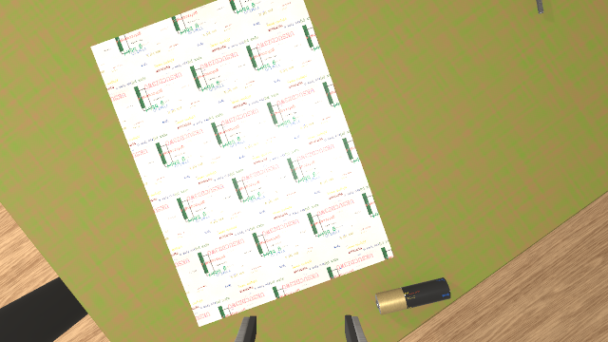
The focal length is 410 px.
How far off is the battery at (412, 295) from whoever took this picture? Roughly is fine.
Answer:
Around 0.4 m
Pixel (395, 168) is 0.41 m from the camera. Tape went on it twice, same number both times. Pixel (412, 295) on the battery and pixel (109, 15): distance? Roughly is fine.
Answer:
Around 0.4 m
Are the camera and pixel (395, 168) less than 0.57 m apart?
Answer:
Yes
